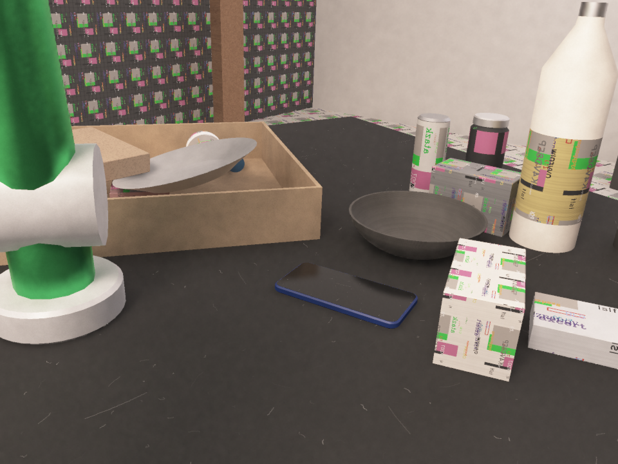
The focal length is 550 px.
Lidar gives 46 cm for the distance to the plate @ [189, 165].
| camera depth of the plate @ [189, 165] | 46 cm |
